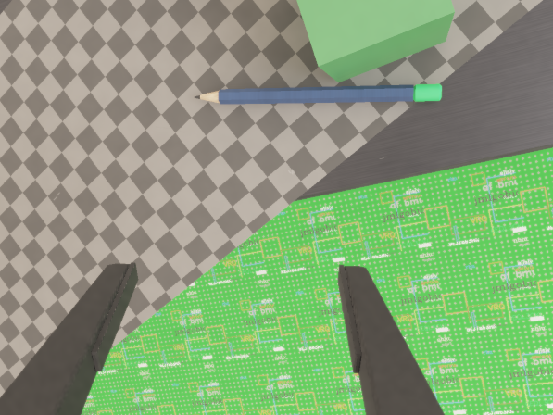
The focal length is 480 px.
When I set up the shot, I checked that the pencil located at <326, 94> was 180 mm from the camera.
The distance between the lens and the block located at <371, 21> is 139 mm.
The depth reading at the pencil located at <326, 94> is 180 mm.
